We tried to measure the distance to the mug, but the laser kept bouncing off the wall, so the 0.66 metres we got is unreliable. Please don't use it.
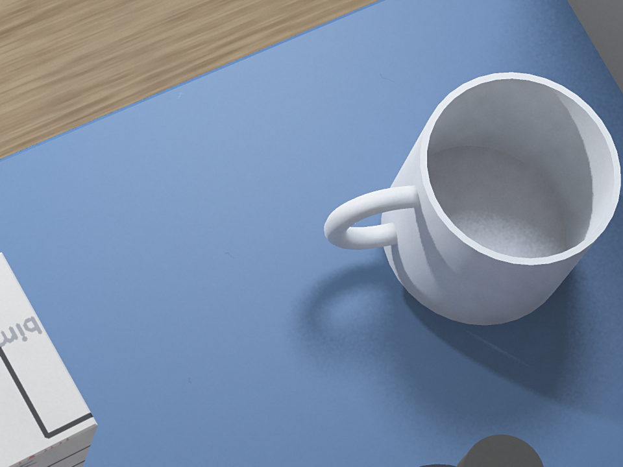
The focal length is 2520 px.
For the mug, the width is 0.12 metres.
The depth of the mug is 1.17 metres.
